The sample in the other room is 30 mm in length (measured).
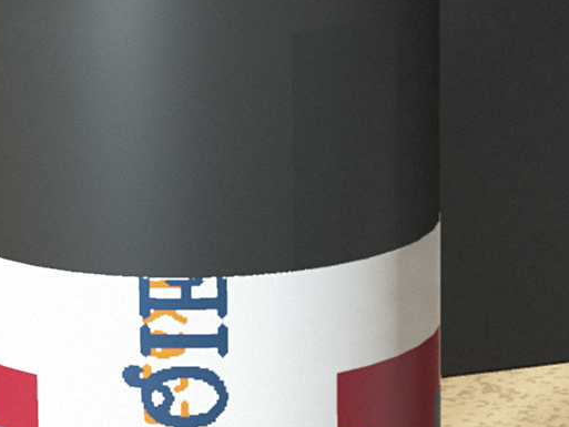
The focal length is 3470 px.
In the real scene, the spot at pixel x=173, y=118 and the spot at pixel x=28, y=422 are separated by 54 mm, point to point.
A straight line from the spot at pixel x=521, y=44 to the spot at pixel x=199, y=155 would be 163 mm long.
